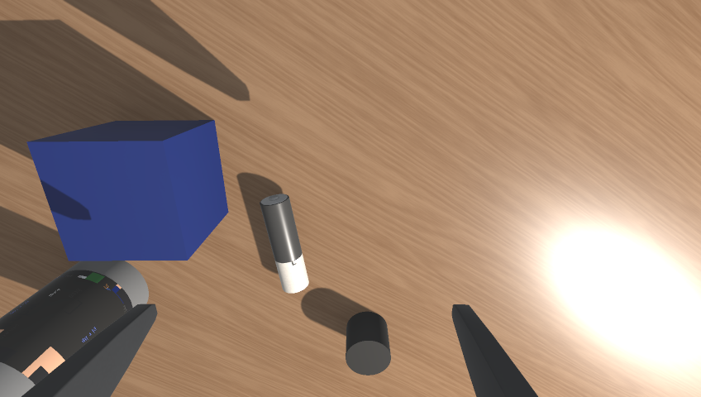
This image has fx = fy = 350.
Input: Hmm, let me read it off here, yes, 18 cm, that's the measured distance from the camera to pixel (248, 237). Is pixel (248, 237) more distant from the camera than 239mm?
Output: no
